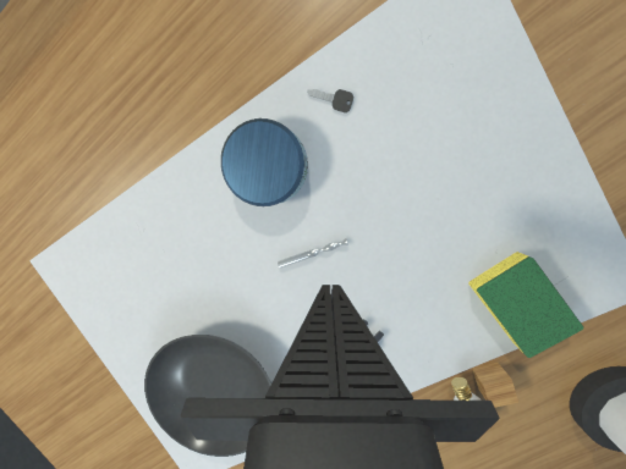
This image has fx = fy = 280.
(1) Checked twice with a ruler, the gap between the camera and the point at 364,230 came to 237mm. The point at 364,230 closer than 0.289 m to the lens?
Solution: yes
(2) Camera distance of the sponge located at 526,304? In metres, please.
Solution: 0.212 m
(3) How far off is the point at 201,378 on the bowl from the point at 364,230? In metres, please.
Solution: 0.219 m
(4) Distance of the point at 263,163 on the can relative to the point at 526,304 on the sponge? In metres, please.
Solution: 0.225 m
